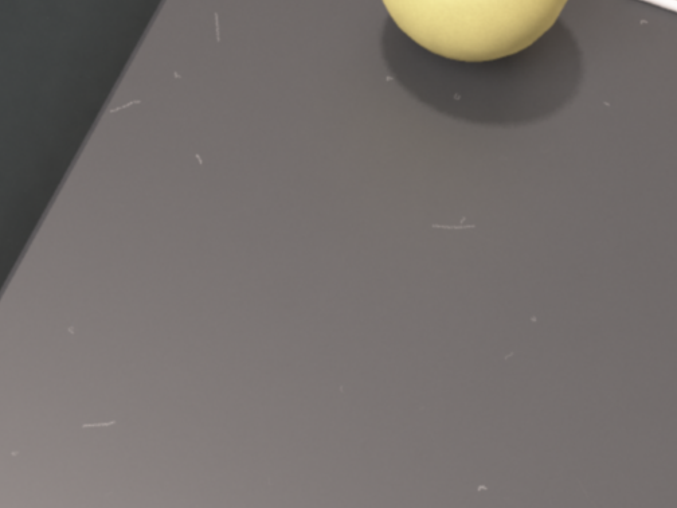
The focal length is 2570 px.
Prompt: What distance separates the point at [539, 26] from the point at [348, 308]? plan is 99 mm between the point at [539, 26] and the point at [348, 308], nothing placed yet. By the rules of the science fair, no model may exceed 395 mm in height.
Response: 103 mm

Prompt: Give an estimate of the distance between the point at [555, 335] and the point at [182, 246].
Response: 101 mm

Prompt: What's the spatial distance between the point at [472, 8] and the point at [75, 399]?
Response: 156 mm

